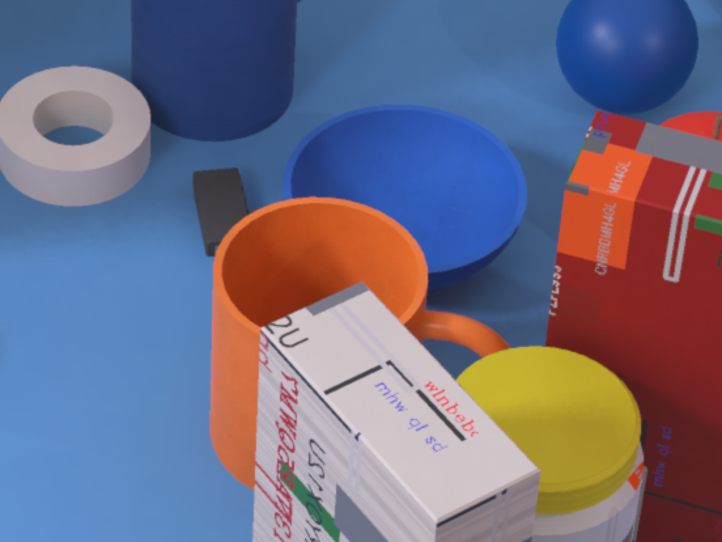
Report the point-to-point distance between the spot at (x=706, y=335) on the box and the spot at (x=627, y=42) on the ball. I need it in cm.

25.1 centimeters

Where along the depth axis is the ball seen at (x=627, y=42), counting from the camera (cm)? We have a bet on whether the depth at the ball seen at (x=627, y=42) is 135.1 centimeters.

131.4 centimeters

